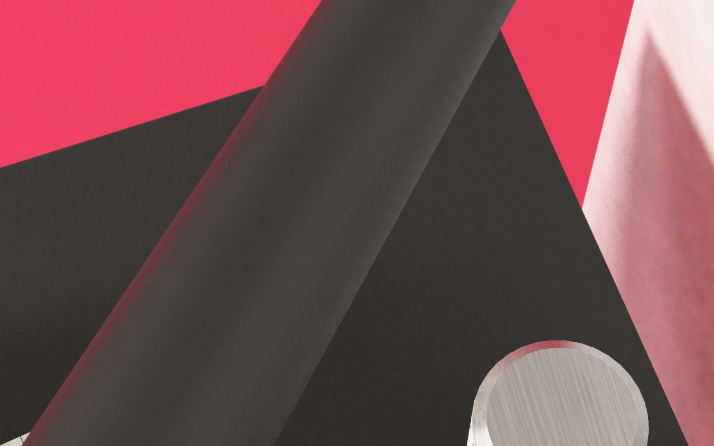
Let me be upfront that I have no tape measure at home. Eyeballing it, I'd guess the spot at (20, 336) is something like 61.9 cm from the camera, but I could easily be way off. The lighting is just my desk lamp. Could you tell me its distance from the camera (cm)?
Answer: 71.2
